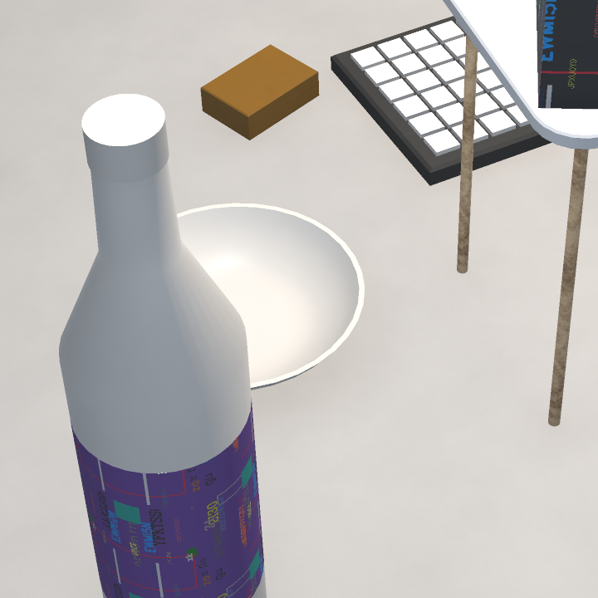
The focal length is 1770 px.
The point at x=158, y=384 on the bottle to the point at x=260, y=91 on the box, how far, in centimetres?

44.6 cm

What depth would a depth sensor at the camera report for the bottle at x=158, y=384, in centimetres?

68.3 cm

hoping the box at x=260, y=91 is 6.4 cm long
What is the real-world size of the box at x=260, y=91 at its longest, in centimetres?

6.5 cm

